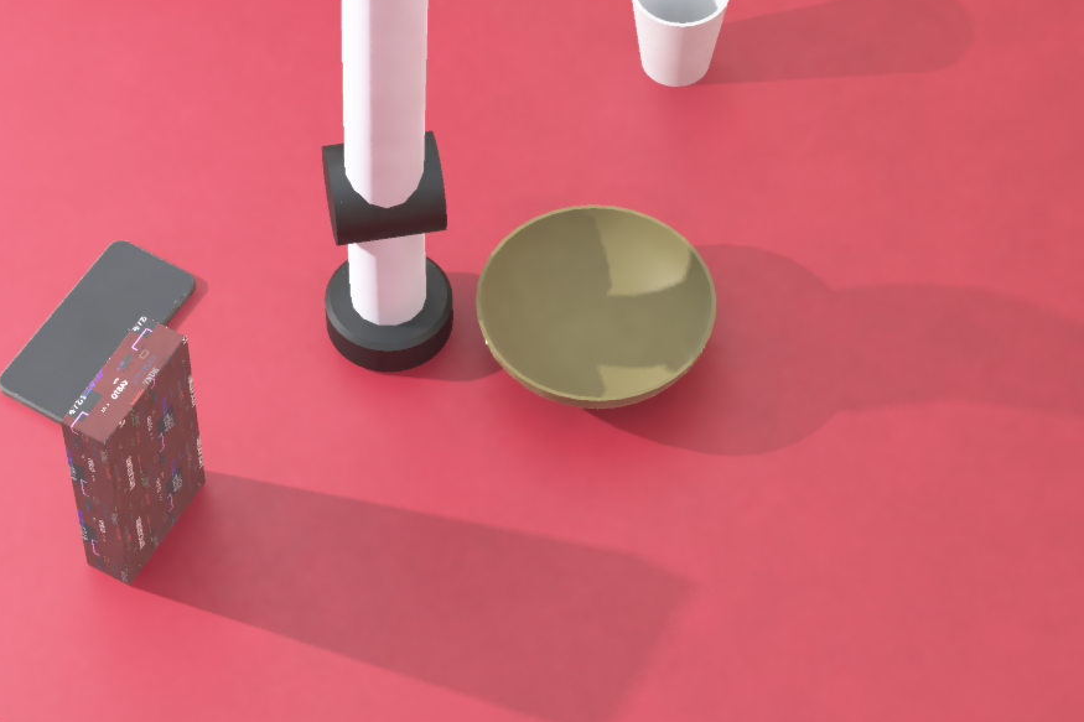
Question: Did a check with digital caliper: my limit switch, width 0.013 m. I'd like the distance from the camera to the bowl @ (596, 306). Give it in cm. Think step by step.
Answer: True size ≈ 17.1 cm
Edge pixels: (476, 306), (715, 306)
Size in pixels = 715 - 476 = 239 px
Focal length ≈ 3420 px
Depth = focal length · true size / size in pixels = 3420 · 17.1 / 239 = 244.7 cm
